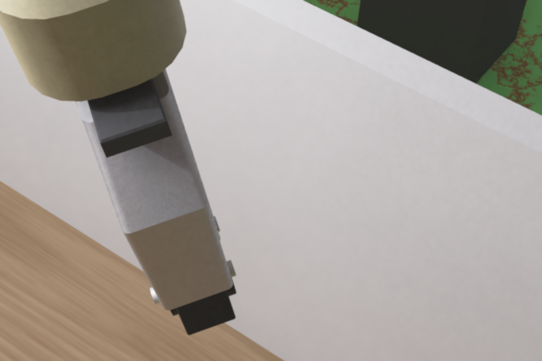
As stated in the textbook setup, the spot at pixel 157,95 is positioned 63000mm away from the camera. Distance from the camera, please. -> Roughly 224mm. The 63000mm figure must have the wrong number or unit.
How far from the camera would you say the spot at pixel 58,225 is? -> About 734mm
